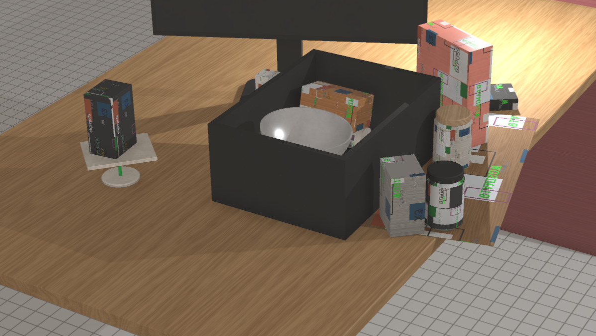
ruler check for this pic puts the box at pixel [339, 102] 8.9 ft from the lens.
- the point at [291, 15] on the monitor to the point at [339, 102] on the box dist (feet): 1
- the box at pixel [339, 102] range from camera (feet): 8.9
